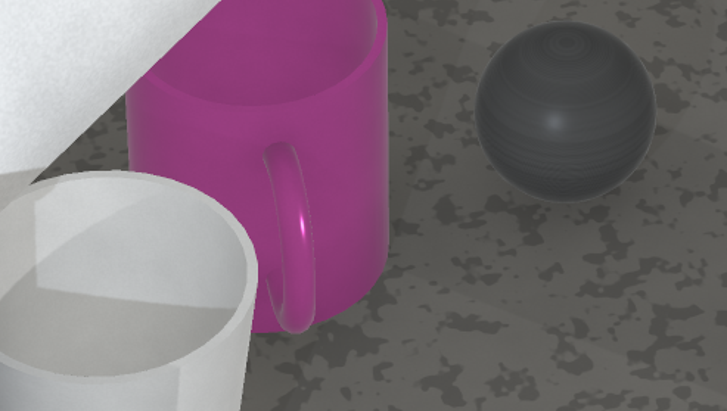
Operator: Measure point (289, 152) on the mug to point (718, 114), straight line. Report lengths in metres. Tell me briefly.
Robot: I get 0.19 metres.
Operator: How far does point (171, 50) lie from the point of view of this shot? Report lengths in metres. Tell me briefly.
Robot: Approximately 1.576 metres.
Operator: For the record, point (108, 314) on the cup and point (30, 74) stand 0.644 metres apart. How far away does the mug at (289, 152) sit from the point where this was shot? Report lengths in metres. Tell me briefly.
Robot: The depth is 1.51 metres.
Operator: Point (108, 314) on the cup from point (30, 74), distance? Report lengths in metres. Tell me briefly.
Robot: From what you told me, 0.644 metres.
